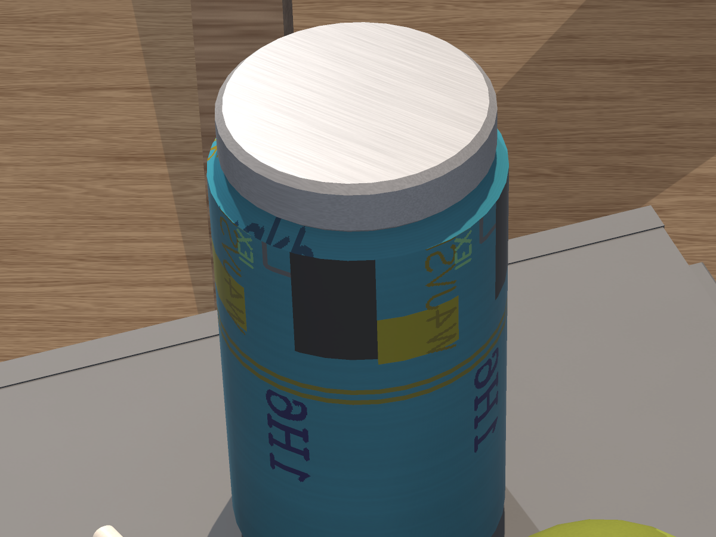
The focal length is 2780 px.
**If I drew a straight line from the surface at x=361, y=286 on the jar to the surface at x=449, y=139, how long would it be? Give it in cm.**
4.2

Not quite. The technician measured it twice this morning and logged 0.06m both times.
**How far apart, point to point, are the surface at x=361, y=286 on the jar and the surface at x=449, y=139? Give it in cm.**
6

